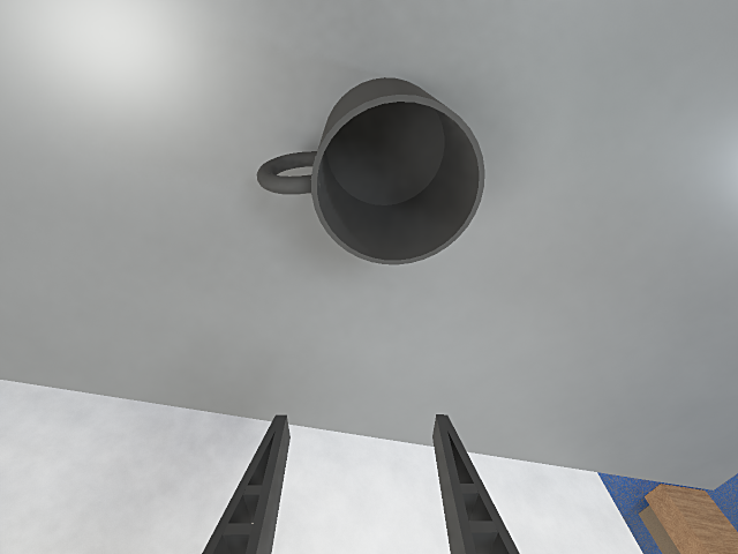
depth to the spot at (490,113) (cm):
27
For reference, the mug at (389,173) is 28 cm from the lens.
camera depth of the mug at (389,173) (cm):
28
